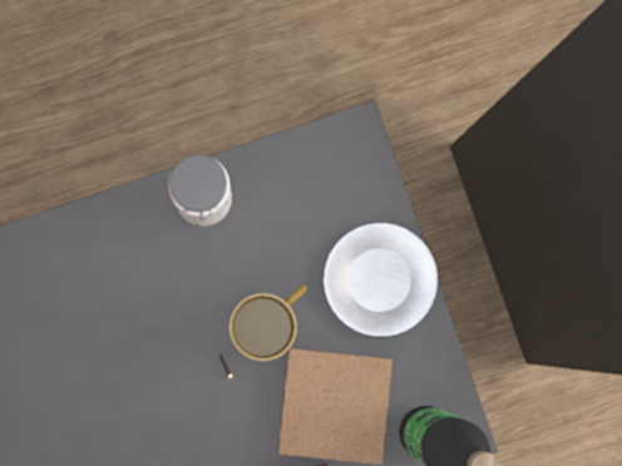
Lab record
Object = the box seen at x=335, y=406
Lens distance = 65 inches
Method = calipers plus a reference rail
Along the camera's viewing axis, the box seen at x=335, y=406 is 65 inches out.
